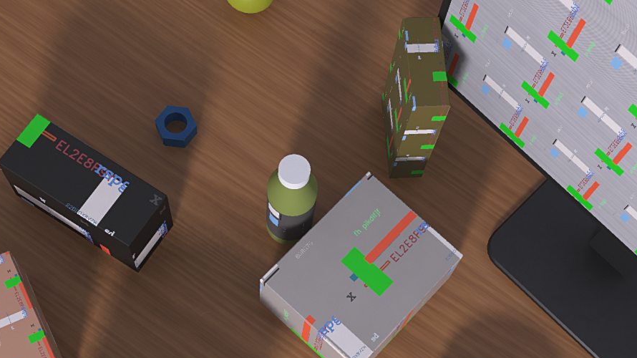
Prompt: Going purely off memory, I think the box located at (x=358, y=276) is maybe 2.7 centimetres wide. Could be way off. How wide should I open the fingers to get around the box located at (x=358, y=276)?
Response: Close to 17.1 centimetres.

